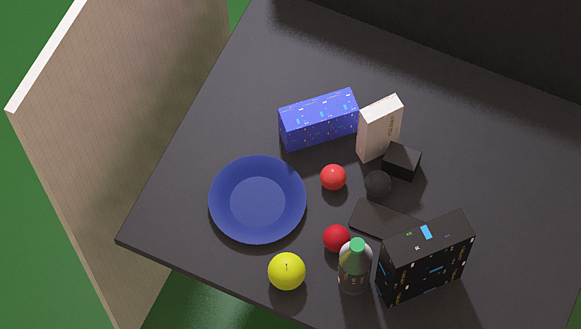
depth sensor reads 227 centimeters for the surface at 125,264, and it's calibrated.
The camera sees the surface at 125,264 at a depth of 227 centimeters.
